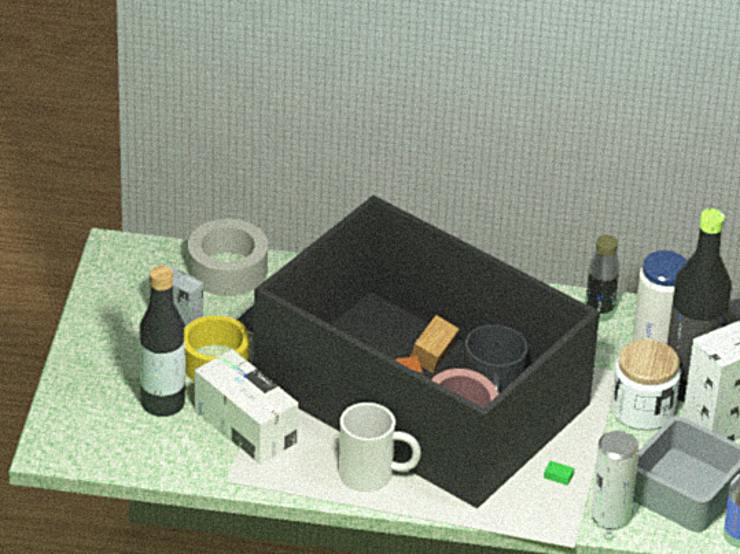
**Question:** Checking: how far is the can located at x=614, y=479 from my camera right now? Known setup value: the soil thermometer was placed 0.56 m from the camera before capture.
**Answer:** About 3.99 m

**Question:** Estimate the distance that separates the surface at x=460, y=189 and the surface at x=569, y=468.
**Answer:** About 0.68 m

